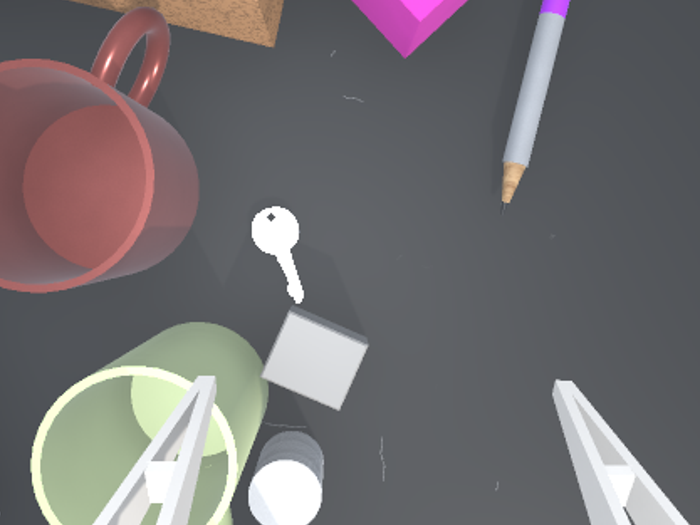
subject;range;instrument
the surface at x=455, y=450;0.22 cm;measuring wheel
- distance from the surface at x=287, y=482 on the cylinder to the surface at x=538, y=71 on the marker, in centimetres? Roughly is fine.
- Roughly 22 cm in a straight line.
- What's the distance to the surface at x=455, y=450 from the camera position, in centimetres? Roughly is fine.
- I think there's been a mix-up: it looks like 34 cm, not 0.22 cm.
